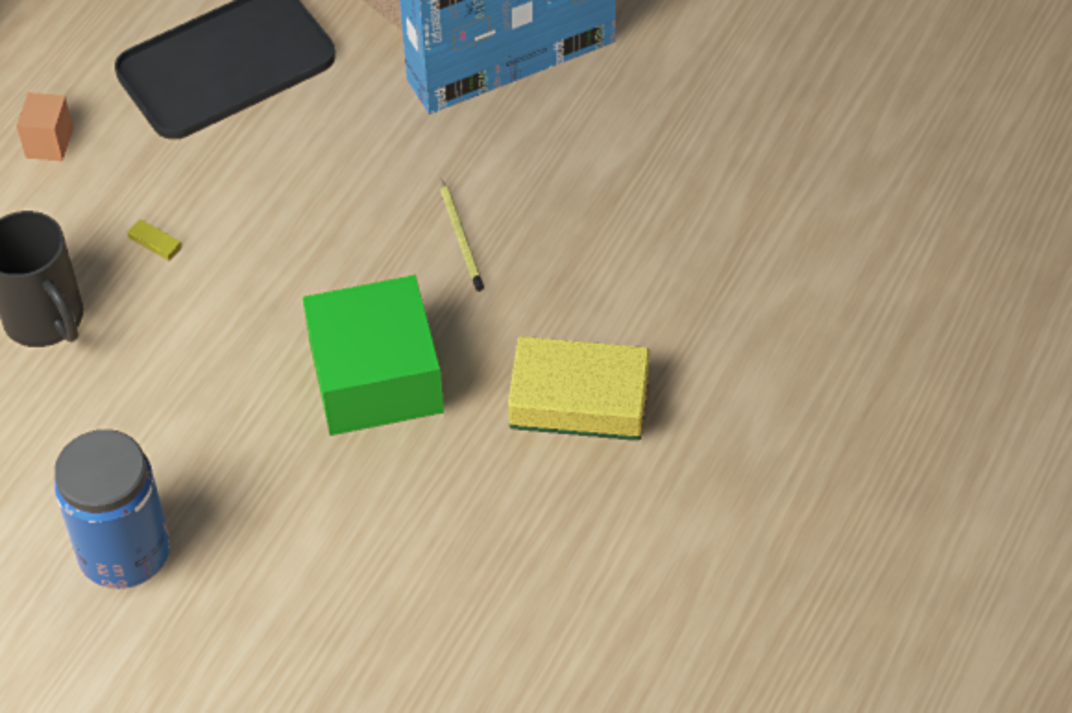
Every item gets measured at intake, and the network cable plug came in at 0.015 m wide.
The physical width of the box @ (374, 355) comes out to 0.1 m.
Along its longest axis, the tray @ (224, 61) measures 0.2 m.
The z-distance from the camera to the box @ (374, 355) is 2.07 m.
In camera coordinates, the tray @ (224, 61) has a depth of 2.37 m.
